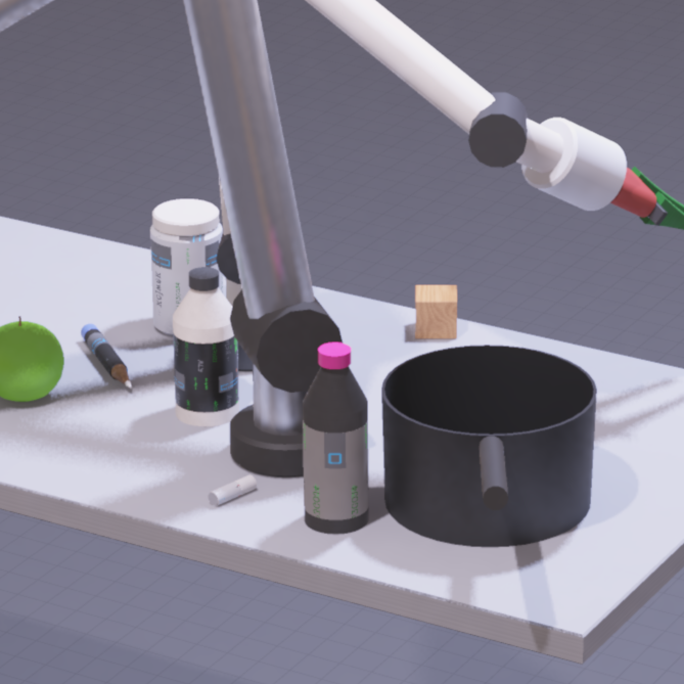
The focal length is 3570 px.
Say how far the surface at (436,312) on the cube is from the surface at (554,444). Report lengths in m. 0.47
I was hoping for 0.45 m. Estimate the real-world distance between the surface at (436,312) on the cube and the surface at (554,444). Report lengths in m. 0.47
